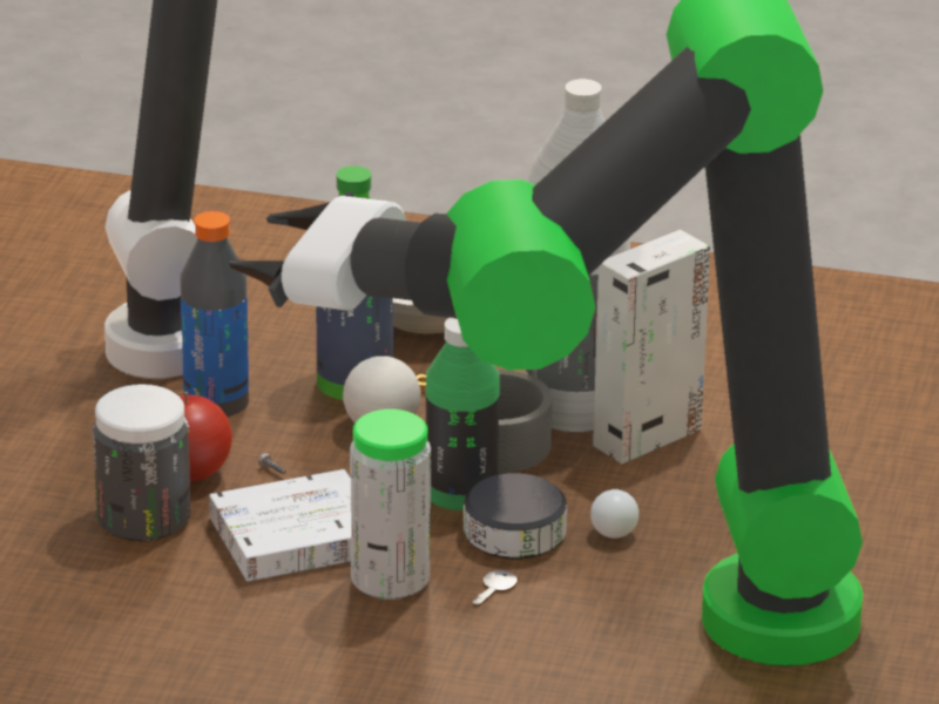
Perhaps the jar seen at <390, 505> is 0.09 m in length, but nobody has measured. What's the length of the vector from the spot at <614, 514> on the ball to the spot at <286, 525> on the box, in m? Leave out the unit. 0.27
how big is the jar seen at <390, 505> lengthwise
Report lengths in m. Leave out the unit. 0.16
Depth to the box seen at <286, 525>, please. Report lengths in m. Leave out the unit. 3.3
